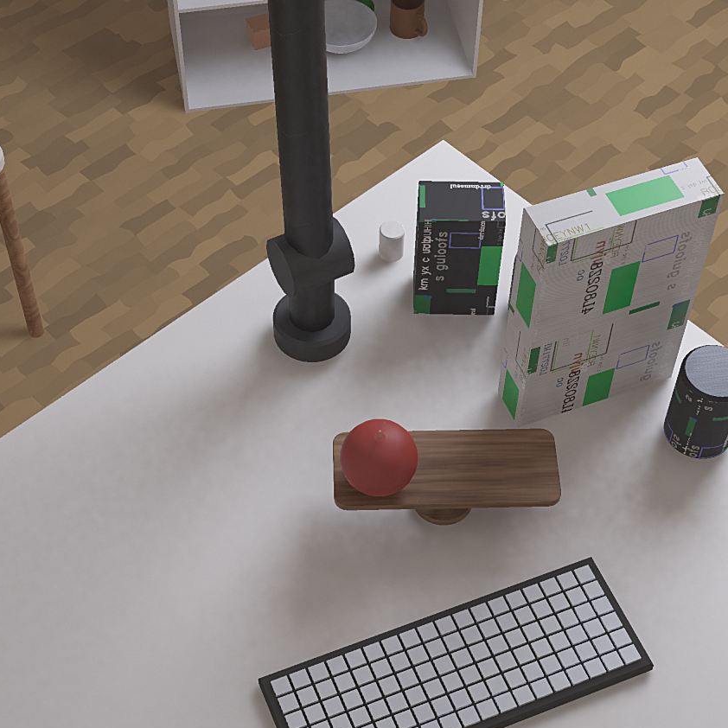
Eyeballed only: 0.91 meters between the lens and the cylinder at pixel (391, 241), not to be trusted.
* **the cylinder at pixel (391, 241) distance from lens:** 1.75 meters
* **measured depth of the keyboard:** 1.45 meters
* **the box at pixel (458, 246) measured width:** 0.09 meters
